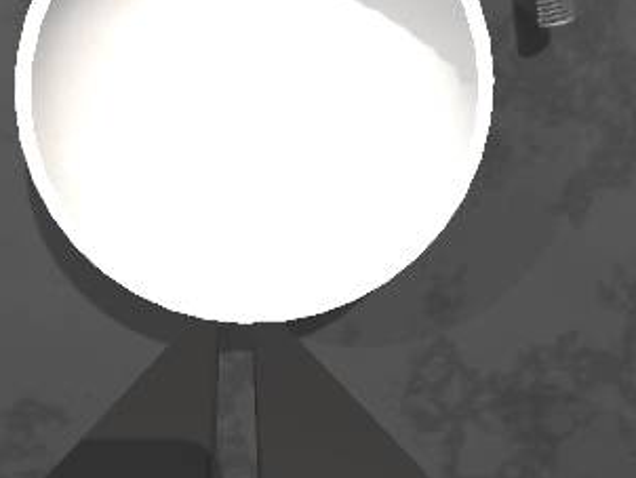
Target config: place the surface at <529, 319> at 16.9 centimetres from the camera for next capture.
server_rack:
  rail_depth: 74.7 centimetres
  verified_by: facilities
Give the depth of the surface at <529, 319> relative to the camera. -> 22.3 centimetres
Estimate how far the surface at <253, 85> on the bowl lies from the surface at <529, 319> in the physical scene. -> 9.9 centimetres
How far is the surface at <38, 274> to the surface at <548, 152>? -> 13.2 centimetres
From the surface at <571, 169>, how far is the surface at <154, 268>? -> 10.7 centimetres
